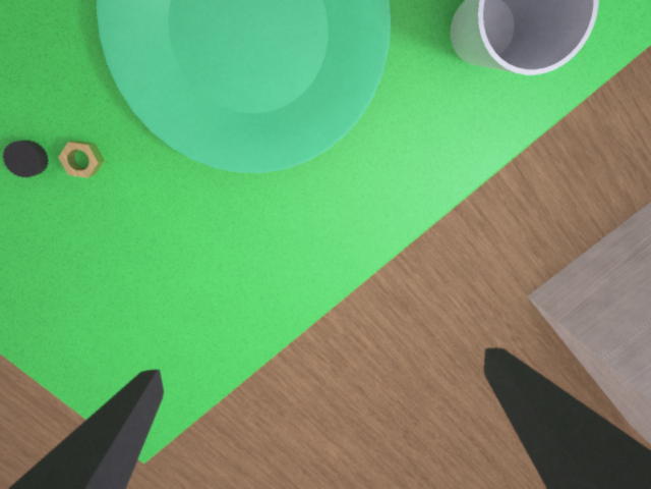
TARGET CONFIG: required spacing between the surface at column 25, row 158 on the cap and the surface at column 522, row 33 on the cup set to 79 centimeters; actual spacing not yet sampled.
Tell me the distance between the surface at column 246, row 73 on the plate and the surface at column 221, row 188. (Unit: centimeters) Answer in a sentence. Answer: In the real scene, the surface at column 246, row 73 on the plate and the surface at column 221, row 188 are separated by 9 centimeters, point to point.
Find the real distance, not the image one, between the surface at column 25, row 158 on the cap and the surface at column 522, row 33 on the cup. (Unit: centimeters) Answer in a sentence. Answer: Measured in 3D, the distance from the surface at column 25, row 158 on the cap to the surface at column 522, row 33 on the cup is 39 centimeters.
